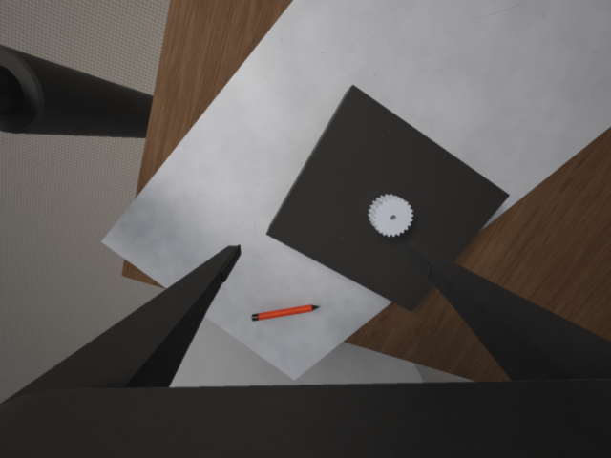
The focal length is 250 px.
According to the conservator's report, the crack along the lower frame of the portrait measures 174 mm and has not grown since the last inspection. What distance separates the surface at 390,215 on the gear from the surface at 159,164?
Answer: Approximately 292 mm.
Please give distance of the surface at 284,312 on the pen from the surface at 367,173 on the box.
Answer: Approximately 238 mm.
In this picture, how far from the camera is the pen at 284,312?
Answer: Approximately 387 mm.
